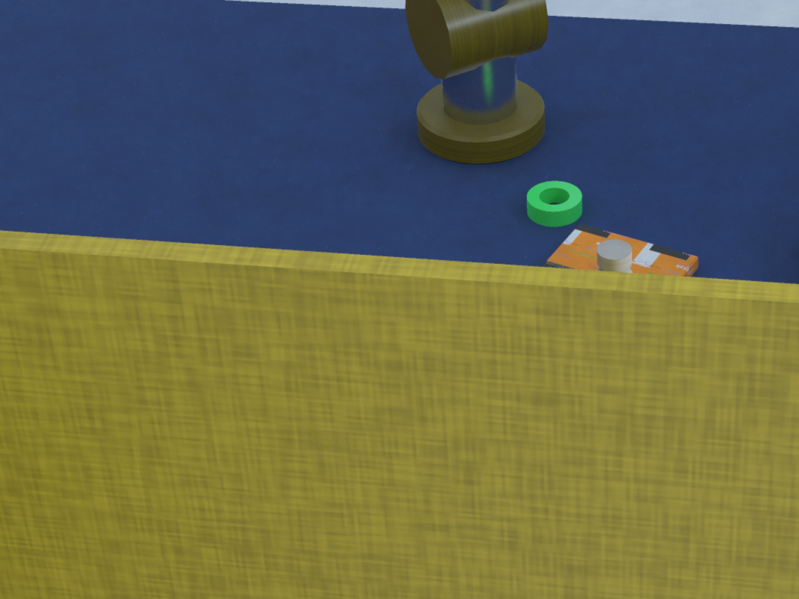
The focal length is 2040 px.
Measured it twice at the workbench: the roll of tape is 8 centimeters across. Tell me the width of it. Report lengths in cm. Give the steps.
Actual span = 8.0 cm, as given
No estimate is needed, so the answer is 8.0 cm.
